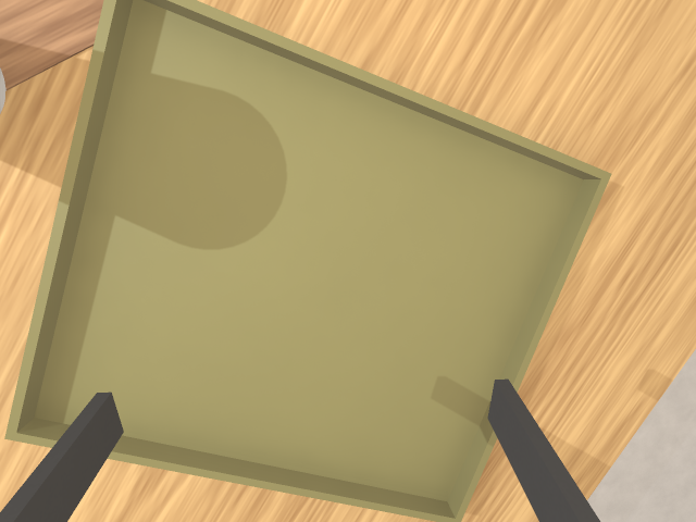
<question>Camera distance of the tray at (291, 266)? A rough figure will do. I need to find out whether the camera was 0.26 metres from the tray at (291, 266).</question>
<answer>Roughly 0.22 metres</answer>
